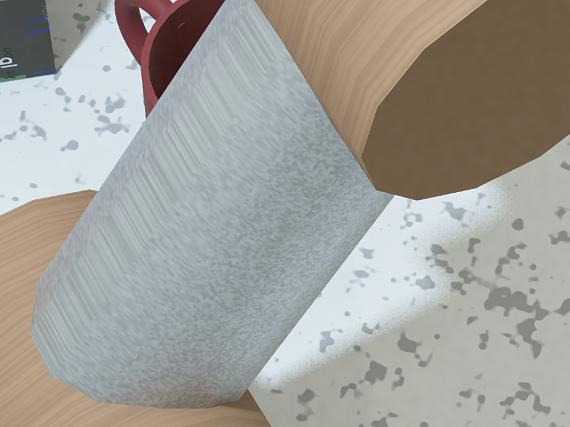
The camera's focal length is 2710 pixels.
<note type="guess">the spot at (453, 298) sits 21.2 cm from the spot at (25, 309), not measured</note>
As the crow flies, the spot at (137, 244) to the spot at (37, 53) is 31.7 cm.
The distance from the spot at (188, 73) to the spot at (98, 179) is 31 cm.
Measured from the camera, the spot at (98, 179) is 109.8 cm away.
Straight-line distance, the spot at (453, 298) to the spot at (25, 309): 26.2 cm.
